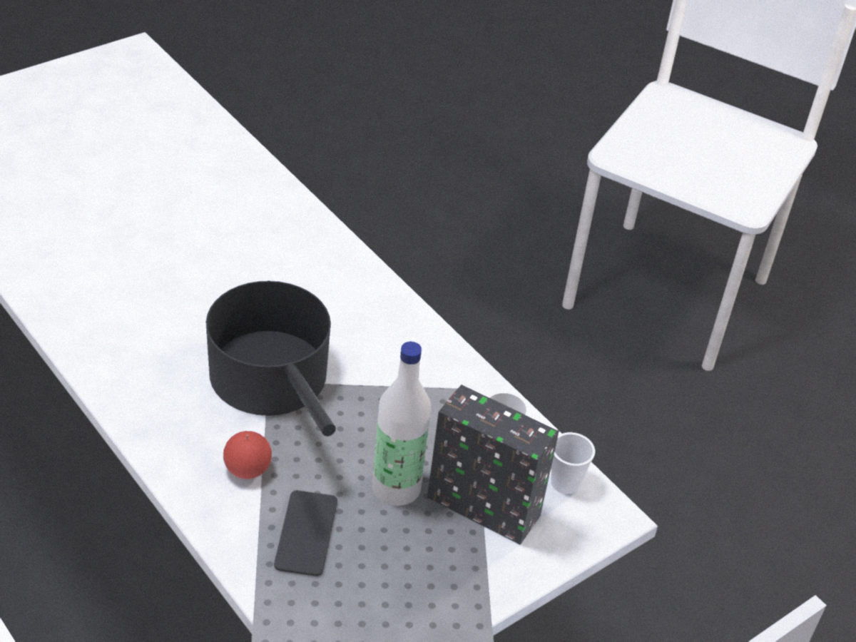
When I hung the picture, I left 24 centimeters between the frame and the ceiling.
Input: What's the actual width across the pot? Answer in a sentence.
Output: The width of the pot is 19 centimeters.
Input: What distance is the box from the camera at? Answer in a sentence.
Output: The distance from the camera to the box is 207 centimeters.
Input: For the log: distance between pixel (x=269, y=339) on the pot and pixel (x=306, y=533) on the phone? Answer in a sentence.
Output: Between pixel (x=269, y=339) on the pot and pixel (x=306, y=533) on the phone, the distance is 42 centimeters.
